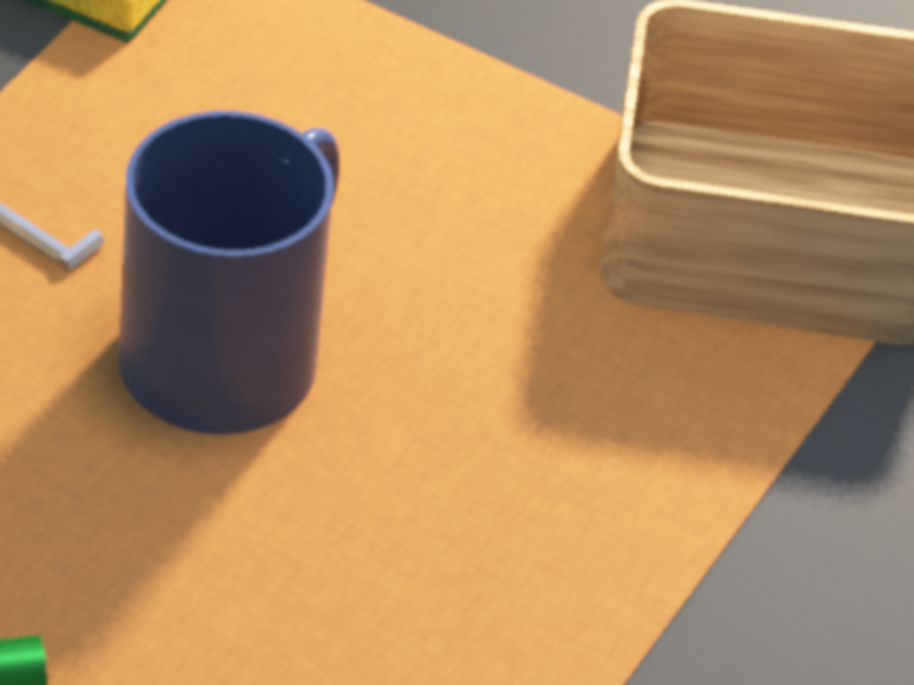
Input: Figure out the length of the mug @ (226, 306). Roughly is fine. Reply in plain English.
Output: I'd put the mug @ (226, 306) at 14 cm.
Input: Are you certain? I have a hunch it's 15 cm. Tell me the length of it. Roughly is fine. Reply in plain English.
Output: I'd put the mug @ (226, 306) at 14 cm.
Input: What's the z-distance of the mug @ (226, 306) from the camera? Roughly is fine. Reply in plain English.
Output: Somewhere near 165 cm.
